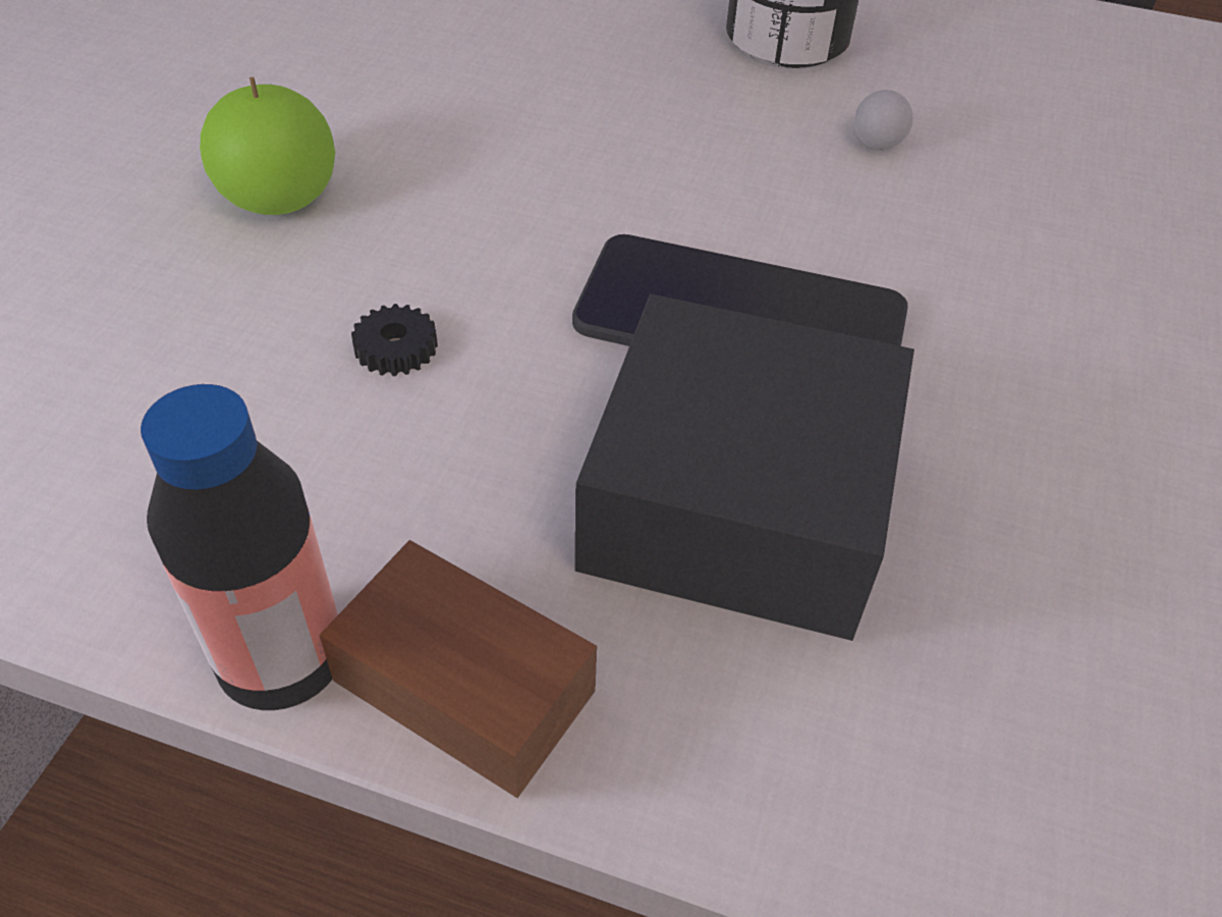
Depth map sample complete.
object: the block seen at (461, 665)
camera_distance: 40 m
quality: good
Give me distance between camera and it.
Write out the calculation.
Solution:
40 m can't be right, so I'll go by the picture.
True span ≈ 5.7 cm
Opposite edges: (413, 731), (502, 592)
Span in pixels = √((502 − 413)² + (731 − 592)²) = 165 px
Focal length ≈ 1120 px
Depth = focal length × true span ÷ span in pixels = 1120 × 5.7 ÷ 165 = 38.7 cm
